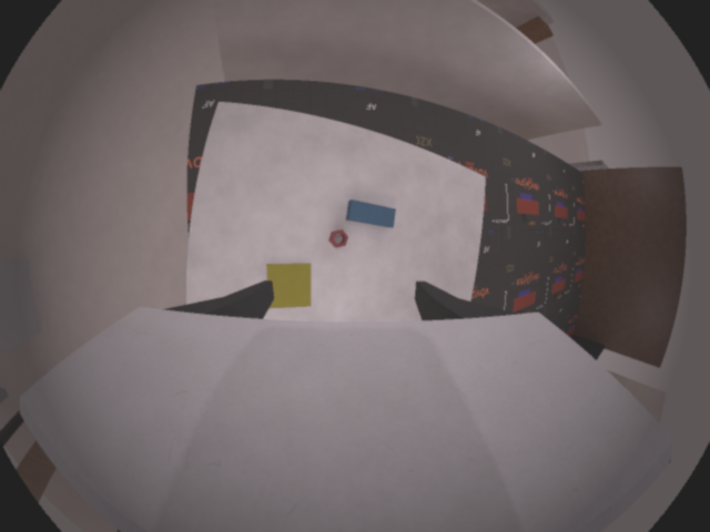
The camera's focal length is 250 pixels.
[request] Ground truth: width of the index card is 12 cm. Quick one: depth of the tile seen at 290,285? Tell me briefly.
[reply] The tile seen at 290,285 has a depth from the camera of 36.8 cm.
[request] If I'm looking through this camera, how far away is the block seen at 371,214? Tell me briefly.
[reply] The block seen at 371,214 has a depth from the camera of 38.6 cm.
